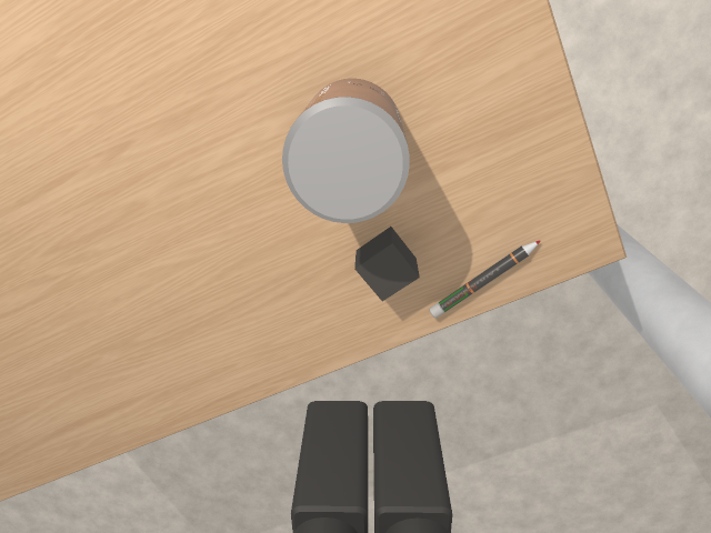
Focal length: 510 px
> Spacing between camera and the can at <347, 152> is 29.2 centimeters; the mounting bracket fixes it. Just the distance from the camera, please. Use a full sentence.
The distance from the camera to the can at <347, 152> is 29.2 centimeters.
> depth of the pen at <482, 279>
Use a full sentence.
Measured from the camera, the pen at <482, 279> is 43.6 centimeters away.
